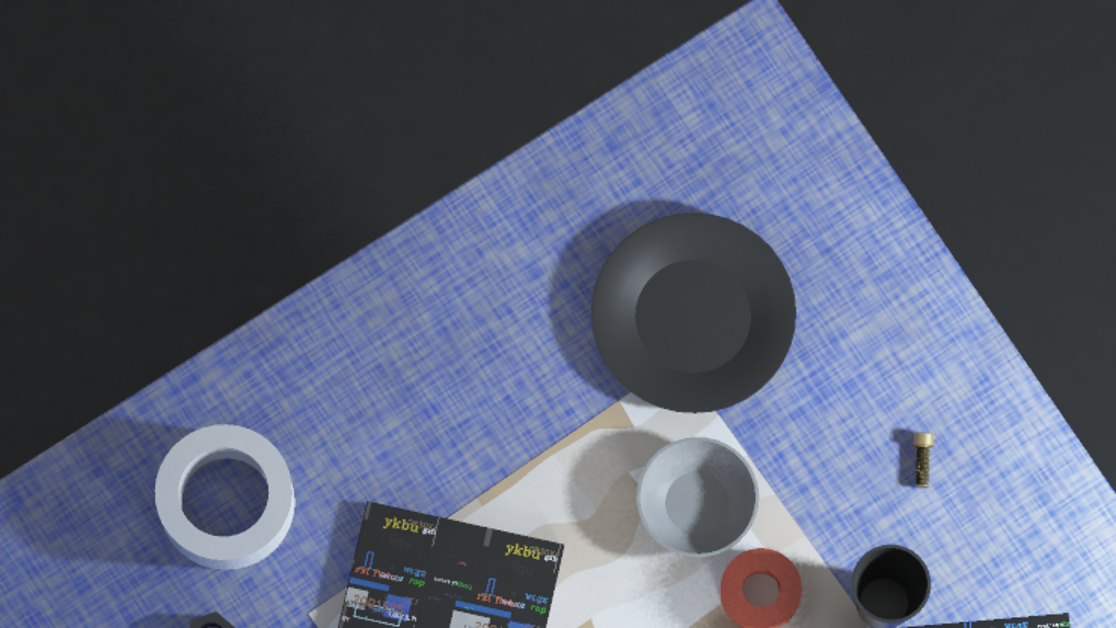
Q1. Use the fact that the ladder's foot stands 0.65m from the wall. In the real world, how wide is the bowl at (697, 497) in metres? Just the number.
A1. 0.1

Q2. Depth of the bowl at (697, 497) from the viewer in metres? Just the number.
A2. 4.79

